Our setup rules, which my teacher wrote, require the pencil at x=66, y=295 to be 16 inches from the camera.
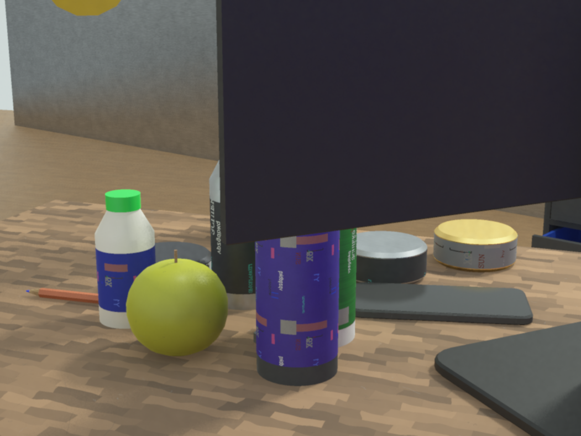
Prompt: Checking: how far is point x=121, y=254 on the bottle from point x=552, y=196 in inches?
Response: approx. 14 inches

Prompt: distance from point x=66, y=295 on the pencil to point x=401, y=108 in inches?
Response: approx. 16.9 inches

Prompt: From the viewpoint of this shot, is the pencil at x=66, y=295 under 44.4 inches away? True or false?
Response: true

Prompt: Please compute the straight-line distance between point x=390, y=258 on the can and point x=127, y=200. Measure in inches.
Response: approx. 10.4 inches

